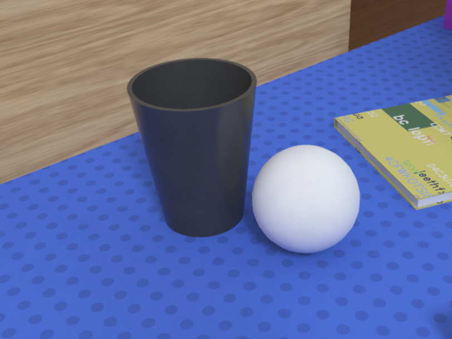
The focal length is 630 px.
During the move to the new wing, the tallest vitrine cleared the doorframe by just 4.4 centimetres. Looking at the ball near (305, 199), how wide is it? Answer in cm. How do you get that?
Distance from the camera ≈ 37.4 cm
Edge pixels: (252, 199), (359, 199)
Size in the image = 359 - 252 = 107 px
Physical size = distance from the camera * size in the image / focal length = 37.4 * 107 / 630 = 6.4 cm
